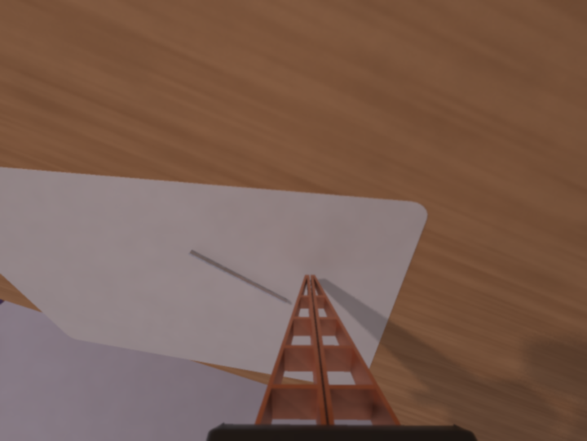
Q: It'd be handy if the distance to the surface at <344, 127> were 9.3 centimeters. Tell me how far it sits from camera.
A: 10.9 centimeters
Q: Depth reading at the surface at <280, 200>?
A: 13.7 centimeters
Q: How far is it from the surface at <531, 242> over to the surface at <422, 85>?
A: 9.4 centimeters
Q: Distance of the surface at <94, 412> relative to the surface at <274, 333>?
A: 49.4 centimeters
